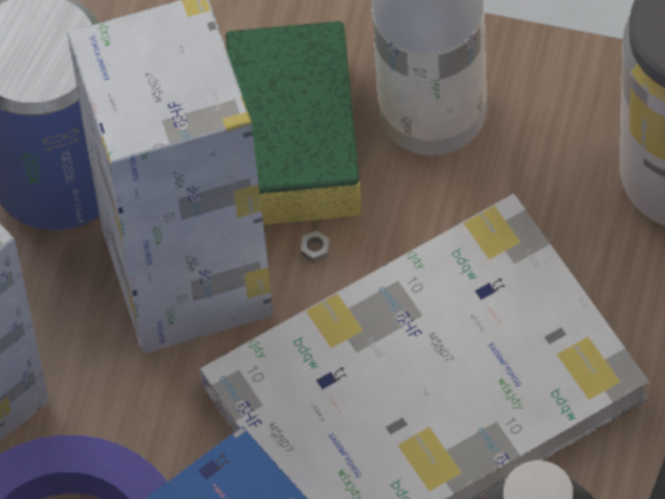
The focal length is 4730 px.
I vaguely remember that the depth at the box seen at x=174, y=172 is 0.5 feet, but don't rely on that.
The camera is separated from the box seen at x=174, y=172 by 6.9 feet.
